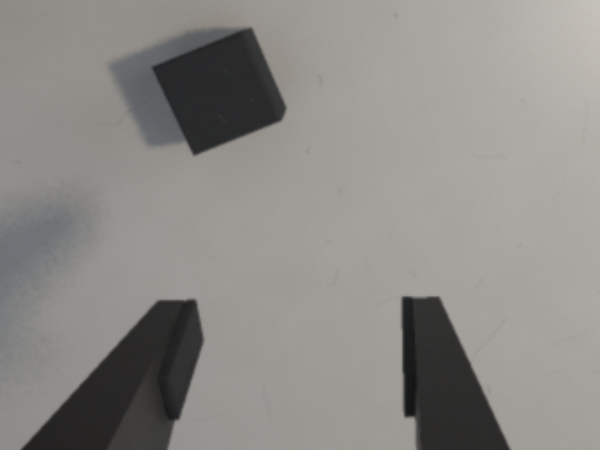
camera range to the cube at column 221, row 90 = 23.7 cm
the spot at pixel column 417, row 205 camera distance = 27.8 cm
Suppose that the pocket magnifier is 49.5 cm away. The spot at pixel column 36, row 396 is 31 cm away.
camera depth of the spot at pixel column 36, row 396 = 31 cm
